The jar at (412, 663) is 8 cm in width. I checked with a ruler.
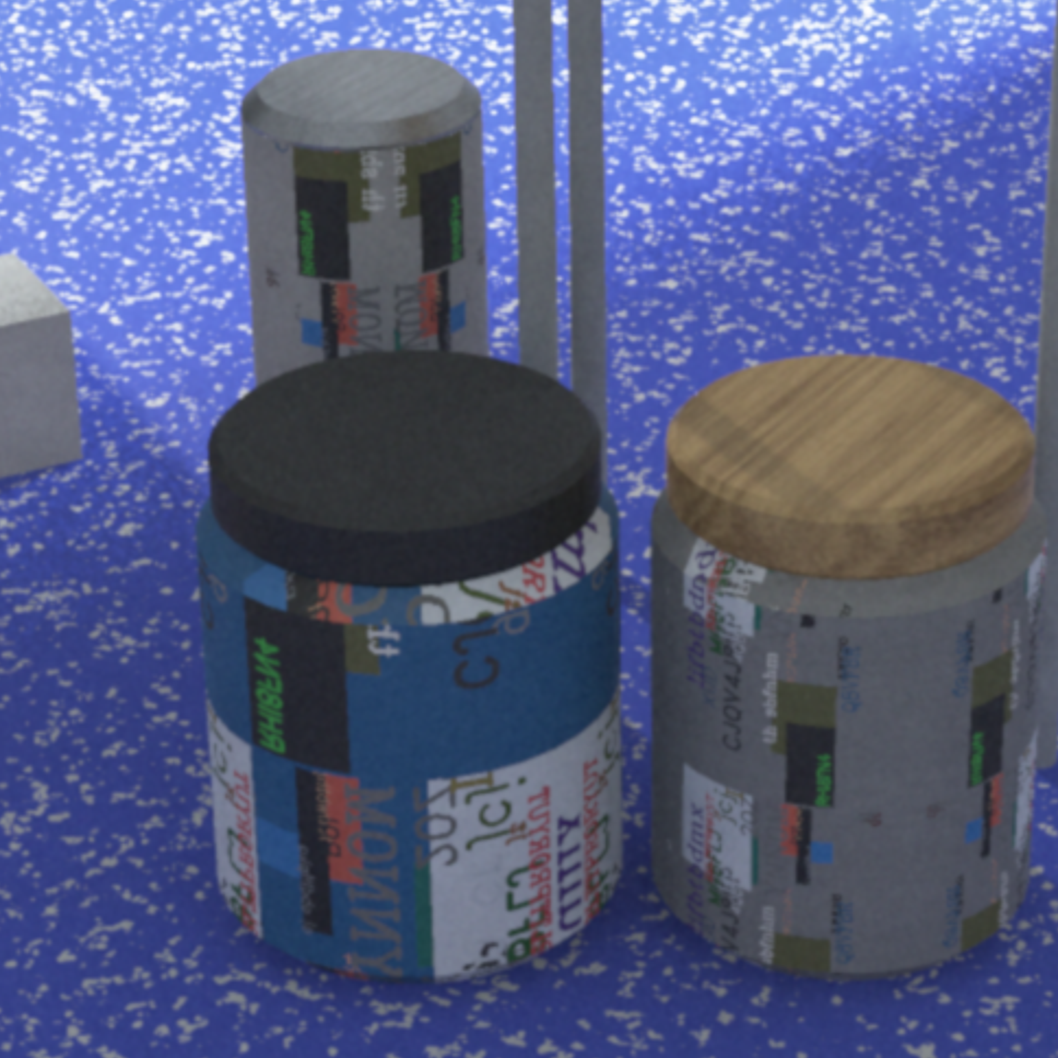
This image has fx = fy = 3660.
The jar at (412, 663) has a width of 8 cm.
